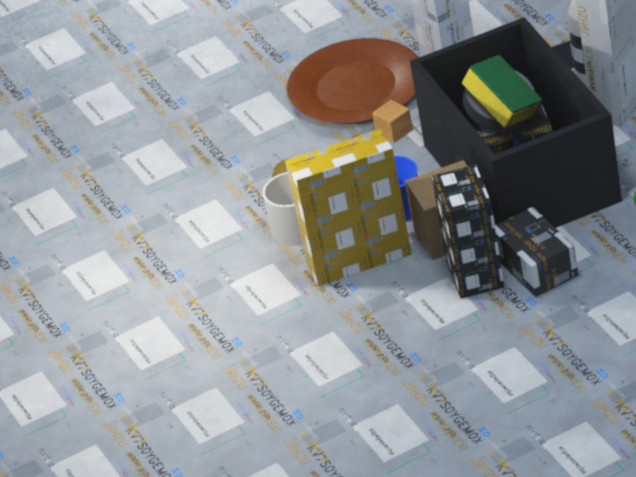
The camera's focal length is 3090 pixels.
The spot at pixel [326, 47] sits 17 feet from the camera.
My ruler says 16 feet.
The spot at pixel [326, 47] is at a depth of 16 feet.
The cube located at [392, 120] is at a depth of 15 feet.
